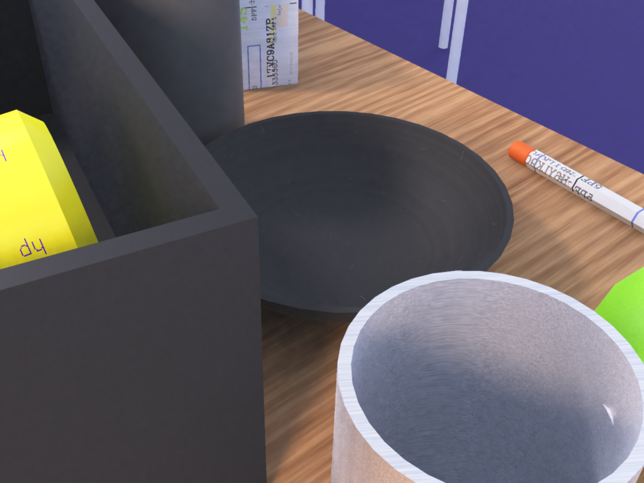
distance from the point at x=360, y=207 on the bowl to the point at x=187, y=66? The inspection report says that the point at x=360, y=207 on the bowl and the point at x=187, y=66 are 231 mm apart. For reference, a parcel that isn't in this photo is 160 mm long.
231 mm.

